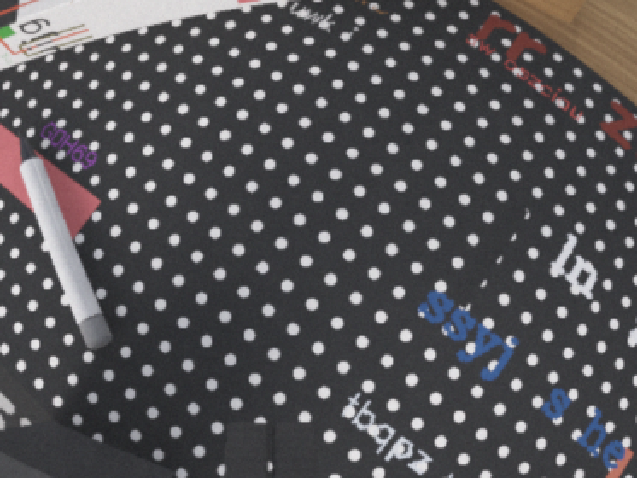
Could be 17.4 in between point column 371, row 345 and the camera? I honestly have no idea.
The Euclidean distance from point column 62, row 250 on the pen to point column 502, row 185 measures 6.3 in.
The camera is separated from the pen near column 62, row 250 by 6.5 in.
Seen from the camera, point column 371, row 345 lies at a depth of 6.6 in.
